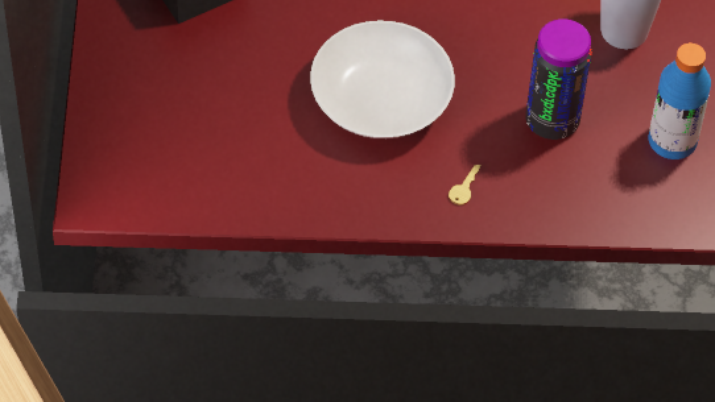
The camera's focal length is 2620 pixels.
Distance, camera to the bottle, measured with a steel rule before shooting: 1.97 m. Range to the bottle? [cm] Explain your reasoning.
Depth ≈ 197.0 cm (your figure)
There's nothing to calculate: the depth is 197.0 cm.
